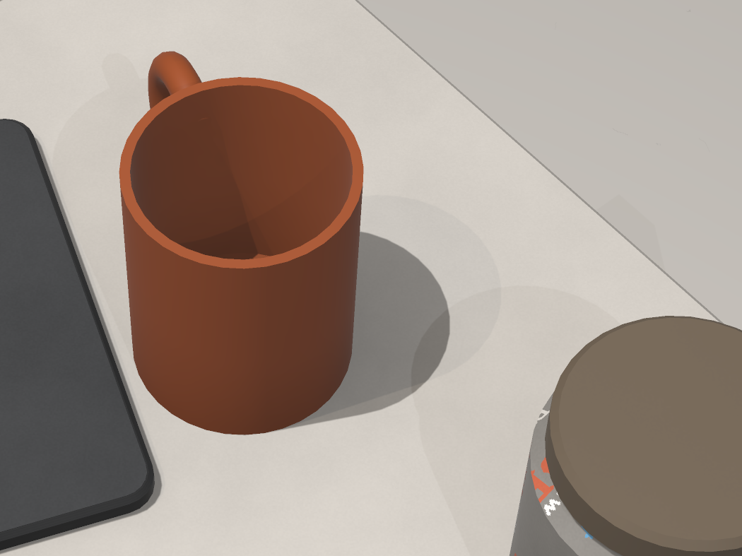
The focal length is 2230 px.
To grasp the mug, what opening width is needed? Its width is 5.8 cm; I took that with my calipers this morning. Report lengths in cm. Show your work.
Physical size = 5.8 cm, as given
There's nothing to calculate: the width is 5.8 cm.
